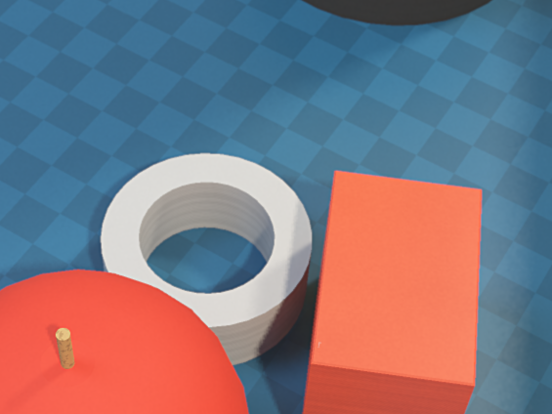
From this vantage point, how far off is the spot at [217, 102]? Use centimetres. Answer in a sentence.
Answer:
Along the camera's viewing axis, the spot at [217, 102] is 34.8 centimeters out.
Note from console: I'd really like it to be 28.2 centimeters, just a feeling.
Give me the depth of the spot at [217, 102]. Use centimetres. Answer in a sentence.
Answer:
The camera sees the spot at [217, 102] at a depth of 34.8 centimeters.
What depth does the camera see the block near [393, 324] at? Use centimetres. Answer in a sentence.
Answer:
Seen from the camera, the block near [393, 324] lies at a depth of 25.9 centimeters.
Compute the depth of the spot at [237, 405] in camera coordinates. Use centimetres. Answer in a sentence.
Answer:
The depth of the spot at [237, 405] is 24.4 centimeters.
